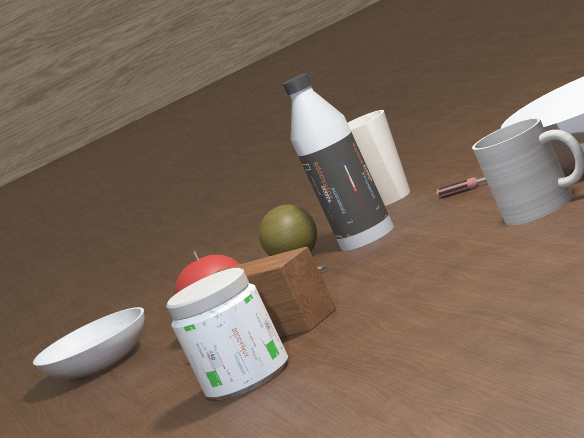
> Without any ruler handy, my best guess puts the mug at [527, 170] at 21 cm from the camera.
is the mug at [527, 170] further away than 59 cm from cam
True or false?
True
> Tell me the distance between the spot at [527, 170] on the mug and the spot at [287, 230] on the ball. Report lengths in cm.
Approximately 37 cm
